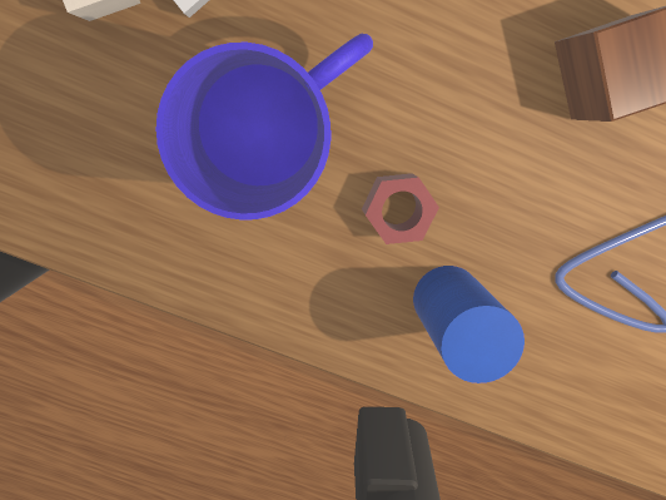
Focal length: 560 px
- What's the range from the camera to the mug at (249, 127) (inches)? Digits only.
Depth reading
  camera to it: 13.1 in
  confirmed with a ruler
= 13.1
